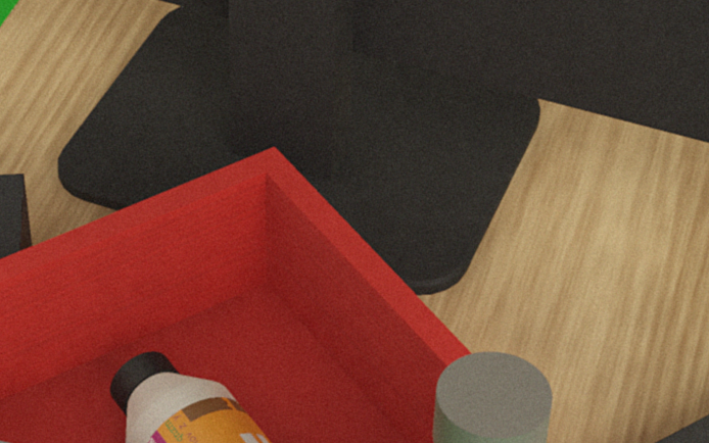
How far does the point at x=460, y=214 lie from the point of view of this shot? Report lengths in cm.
98.9 centimetres
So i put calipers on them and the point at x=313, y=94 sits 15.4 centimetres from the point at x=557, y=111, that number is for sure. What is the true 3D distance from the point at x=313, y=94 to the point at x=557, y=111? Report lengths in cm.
15.4 centimetres
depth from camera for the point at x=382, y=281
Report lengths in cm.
83 centimetres
